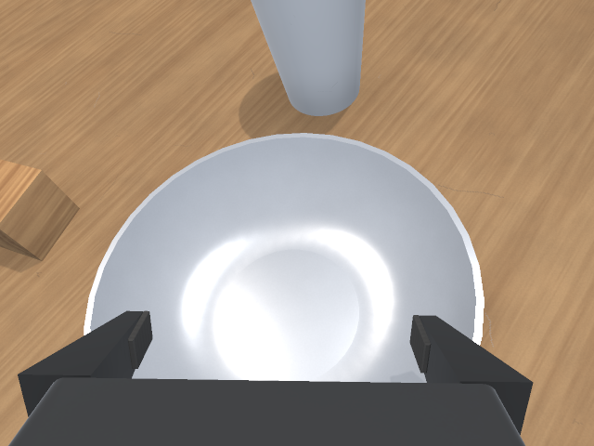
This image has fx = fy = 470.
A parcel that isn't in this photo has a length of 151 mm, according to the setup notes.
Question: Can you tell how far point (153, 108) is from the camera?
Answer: 344 mm

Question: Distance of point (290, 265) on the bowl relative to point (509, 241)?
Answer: 114 mm

